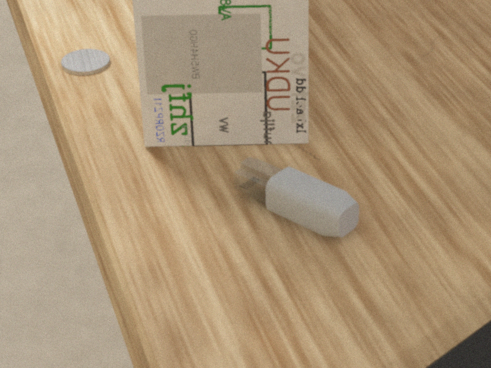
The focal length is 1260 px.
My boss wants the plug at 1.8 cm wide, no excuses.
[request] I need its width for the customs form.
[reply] 1.6 cm
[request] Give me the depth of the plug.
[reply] 41 cm
